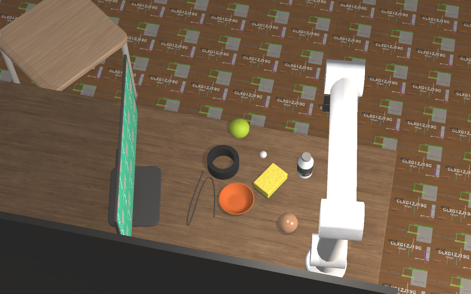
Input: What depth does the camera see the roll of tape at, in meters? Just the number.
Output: 3.12
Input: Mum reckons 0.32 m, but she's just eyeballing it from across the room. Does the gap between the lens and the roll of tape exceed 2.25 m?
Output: Yes.
